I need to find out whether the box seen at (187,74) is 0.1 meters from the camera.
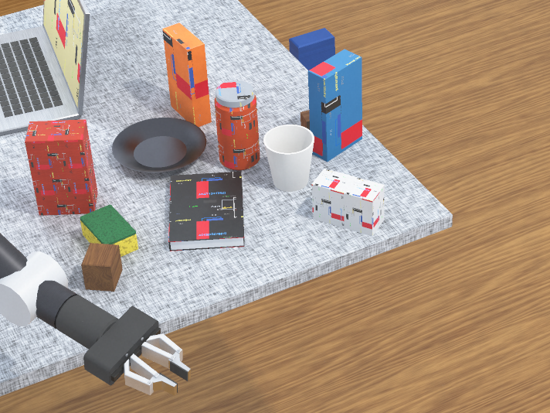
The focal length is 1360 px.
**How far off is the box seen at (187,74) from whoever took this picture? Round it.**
The camera is 2.5 meters from the box seen at (187,74).

